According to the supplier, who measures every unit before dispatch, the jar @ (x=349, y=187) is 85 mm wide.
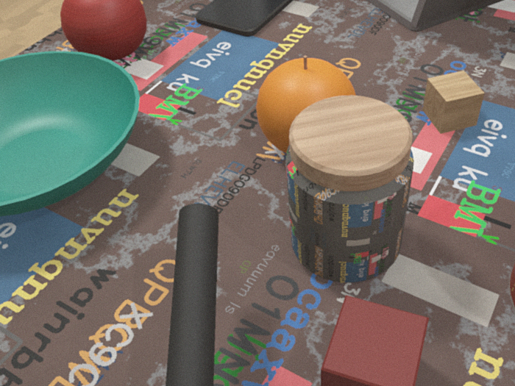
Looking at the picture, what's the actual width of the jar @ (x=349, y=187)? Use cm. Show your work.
True span = 8.5 cm (from the question)
So the width is 8.5 cm.
